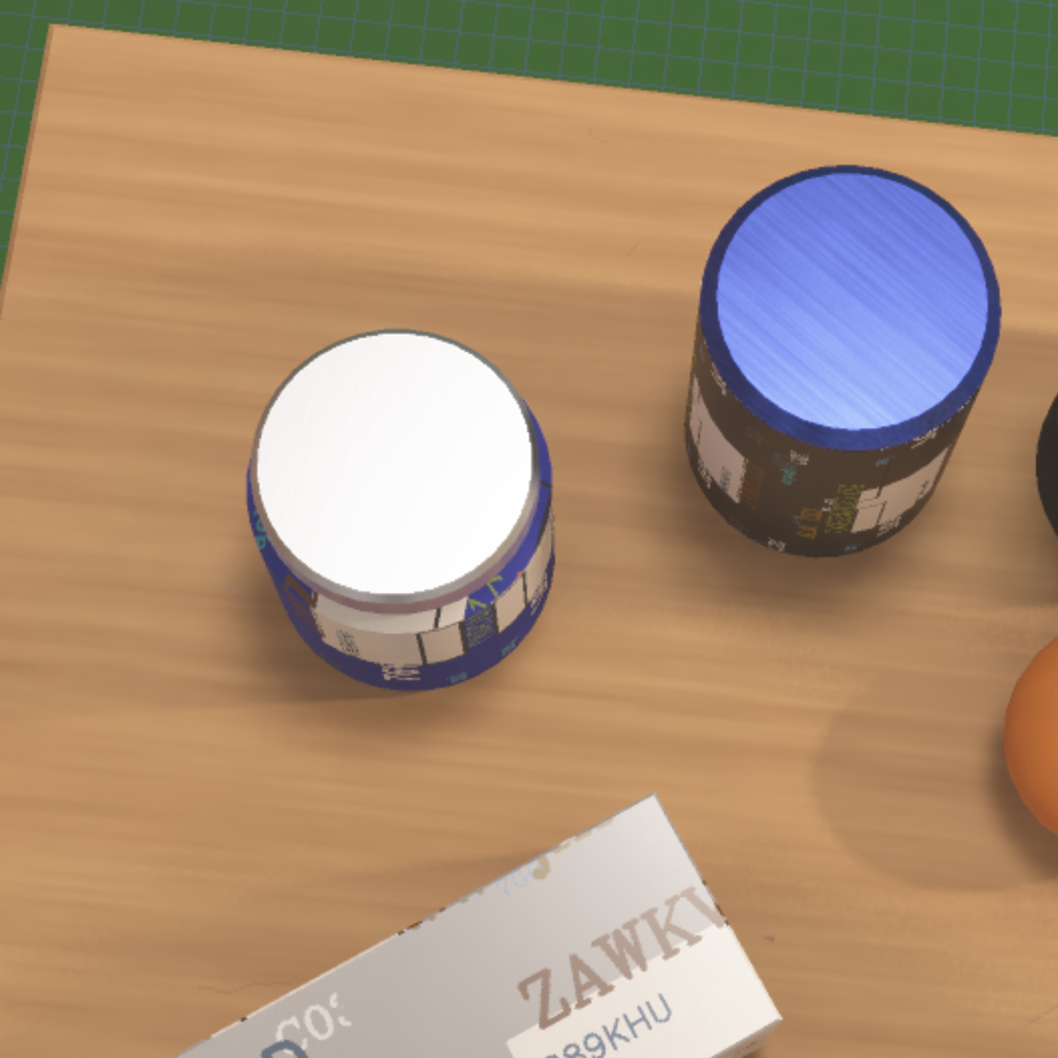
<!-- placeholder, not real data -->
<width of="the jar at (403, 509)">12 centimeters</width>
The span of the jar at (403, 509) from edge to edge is 7 centimeters.
